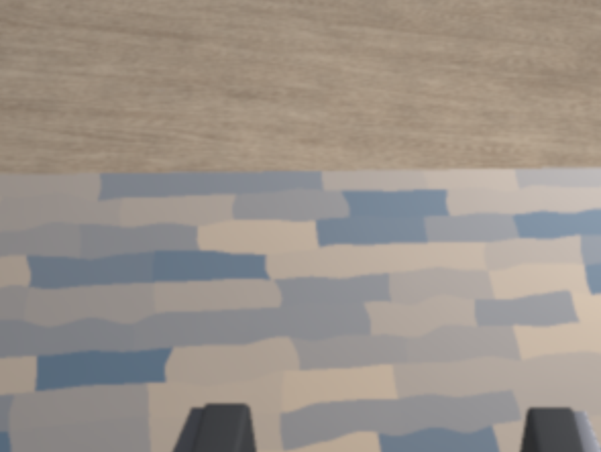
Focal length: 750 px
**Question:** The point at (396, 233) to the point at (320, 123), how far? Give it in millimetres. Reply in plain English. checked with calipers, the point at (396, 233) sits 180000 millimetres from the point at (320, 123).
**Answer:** About 887 millimetres, going by the photo. Is 180000 millimetres a typo?

